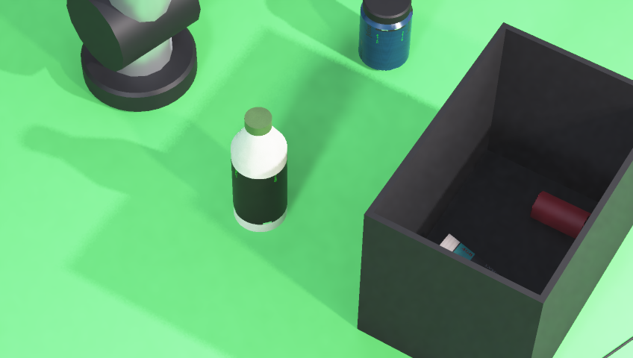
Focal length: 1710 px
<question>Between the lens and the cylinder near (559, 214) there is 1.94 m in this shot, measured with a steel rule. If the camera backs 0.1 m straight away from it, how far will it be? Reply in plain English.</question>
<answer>It works out to 2.04 m.</answer>
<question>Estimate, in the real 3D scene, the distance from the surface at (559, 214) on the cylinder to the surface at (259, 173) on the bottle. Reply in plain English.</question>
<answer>It comes to 0.35 m.</answer>
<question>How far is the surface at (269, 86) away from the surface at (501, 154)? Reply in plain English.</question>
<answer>0.3 m</answer>
